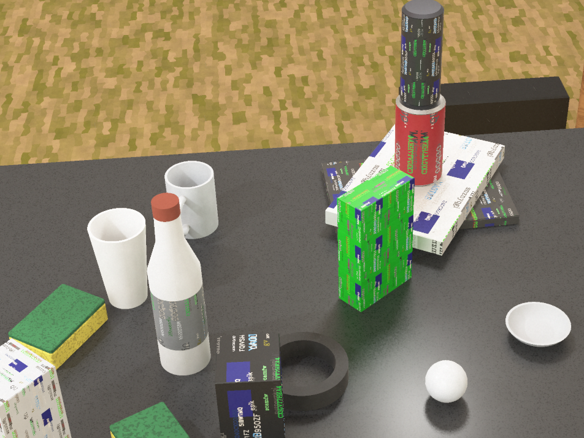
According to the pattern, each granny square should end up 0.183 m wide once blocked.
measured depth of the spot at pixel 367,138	3.177 m
